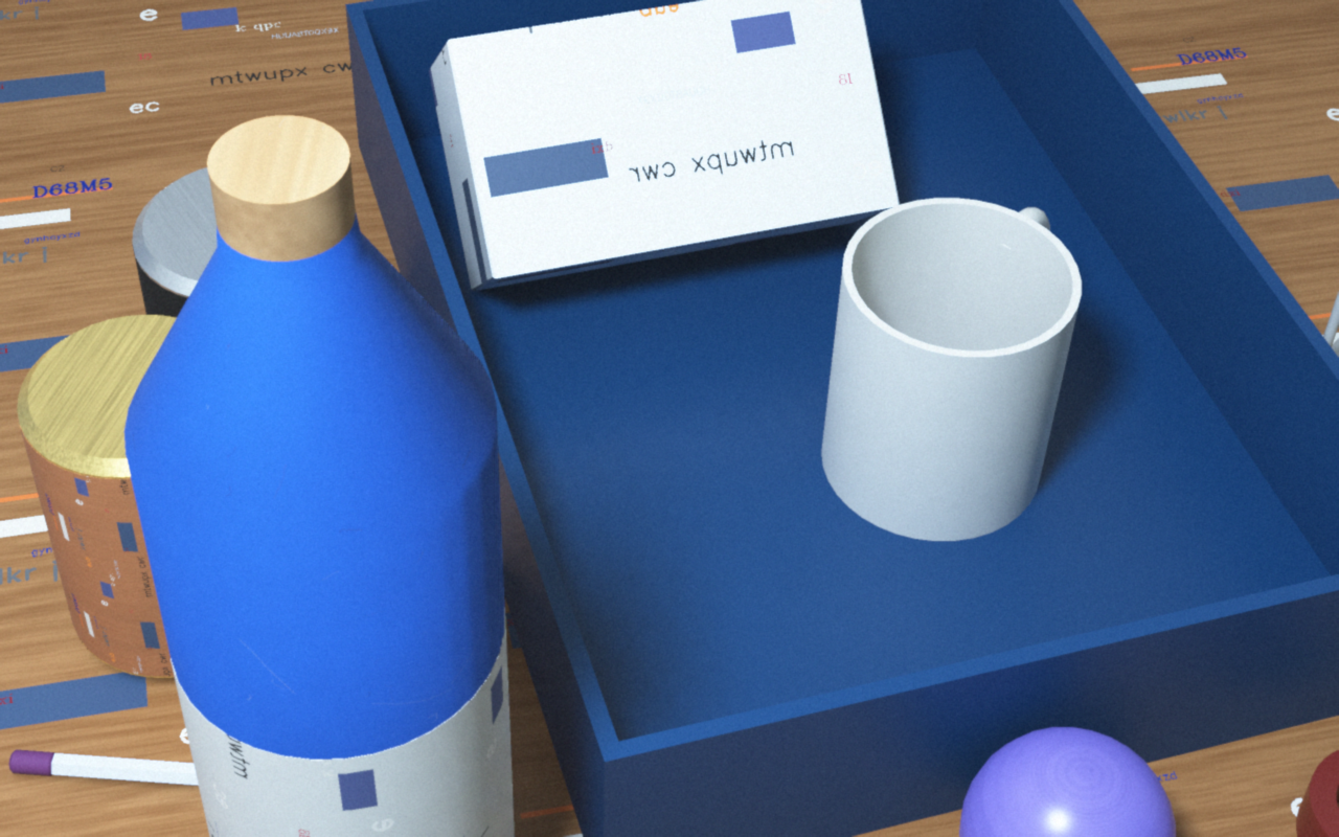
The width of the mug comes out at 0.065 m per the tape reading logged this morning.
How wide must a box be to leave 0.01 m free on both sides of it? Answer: That comes to 0.085 m.
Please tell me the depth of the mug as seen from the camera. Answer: The camera is 0.598 m from the mug.
